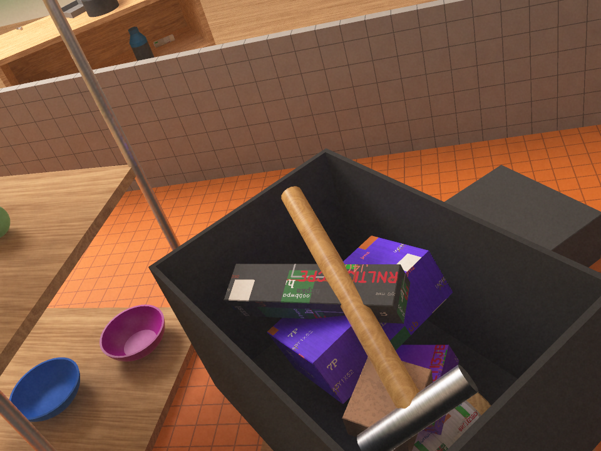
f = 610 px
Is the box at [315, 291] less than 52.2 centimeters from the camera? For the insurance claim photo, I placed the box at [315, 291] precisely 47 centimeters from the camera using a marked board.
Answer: Yes.
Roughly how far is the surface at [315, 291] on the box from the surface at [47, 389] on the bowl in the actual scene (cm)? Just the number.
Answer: 35.3
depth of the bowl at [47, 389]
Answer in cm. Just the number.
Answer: 64.7
